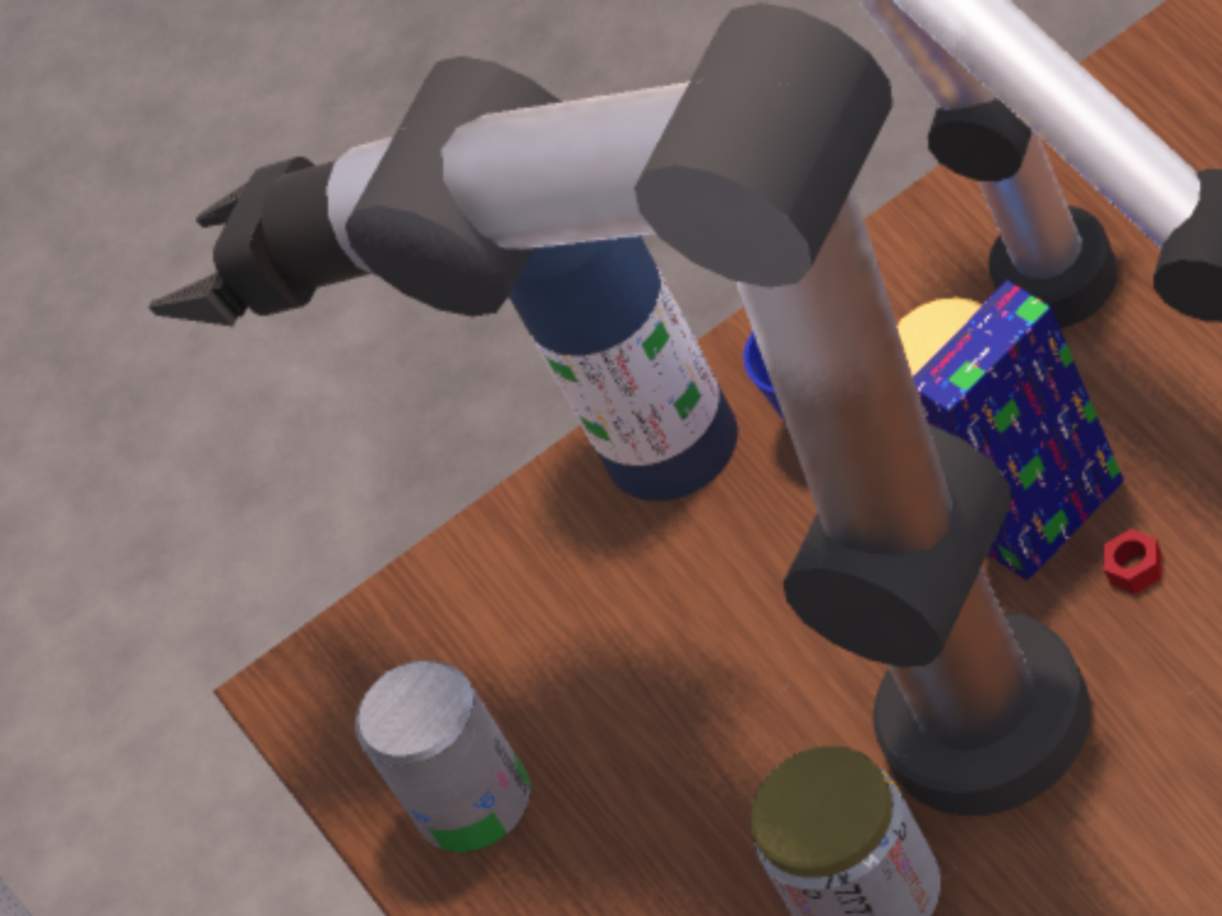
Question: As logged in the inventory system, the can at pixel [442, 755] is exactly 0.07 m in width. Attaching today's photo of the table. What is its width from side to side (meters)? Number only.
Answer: 0.07

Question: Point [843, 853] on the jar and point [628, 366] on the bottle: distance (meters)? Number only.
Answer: 0.37

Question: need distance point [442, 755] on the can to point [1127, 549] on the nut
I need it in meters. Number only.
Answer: 0.42

